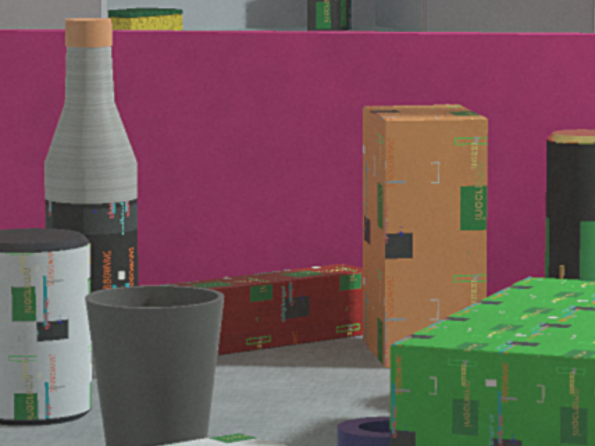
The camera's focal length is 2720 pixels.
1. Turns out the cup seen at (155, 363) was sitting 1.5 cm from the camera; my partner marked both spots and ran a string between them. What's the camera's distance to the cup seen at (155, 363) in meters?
I think there's been a mix-up: it looks like 1.48 meters, not 1.5 cm.
